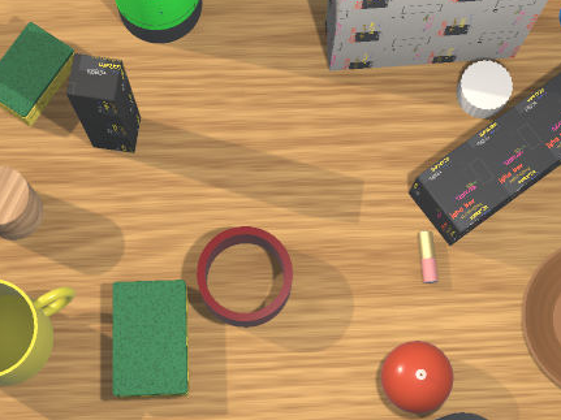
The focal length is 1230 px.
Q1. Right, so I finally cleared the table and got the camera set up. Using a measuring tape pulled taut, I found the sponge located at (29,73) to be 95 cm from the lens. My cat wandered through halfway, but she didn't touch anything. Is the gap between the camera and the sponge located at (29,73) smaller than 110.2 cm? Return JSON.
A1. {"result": true}

